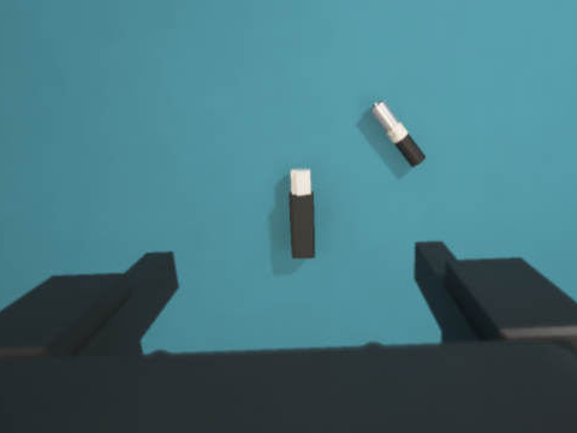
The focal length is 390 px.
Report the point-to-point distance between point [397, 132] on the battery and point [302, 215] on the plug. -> Around 3 in.
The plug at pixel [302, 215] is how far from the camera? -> 9.5 in, roughly.
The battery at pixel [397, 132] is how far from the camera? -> Maybe 8.9 in.
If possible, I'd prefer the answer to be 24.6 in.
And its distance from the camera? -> 8.9 in, roughly.
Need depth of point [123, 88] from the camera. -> Around 9.5 in.
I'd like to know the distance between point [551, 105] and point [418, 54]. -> approx 3.5 in
